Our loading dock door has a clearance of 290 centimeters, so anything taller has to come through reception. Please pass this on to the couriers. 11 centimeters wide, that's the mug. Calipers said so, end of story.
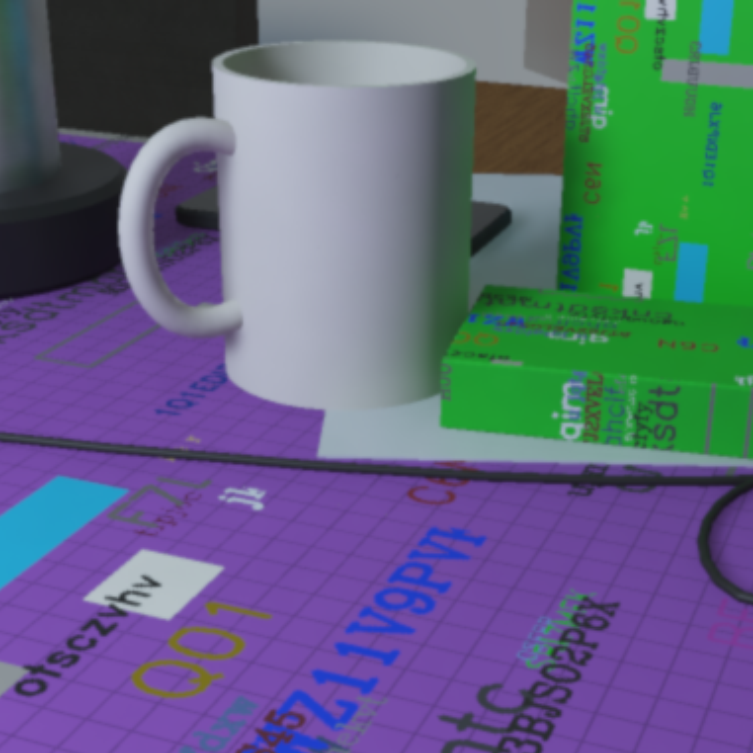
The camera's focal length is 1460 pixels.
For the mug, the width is 11 centimeters.
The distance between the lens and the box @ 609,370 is 44.1 centimeters.
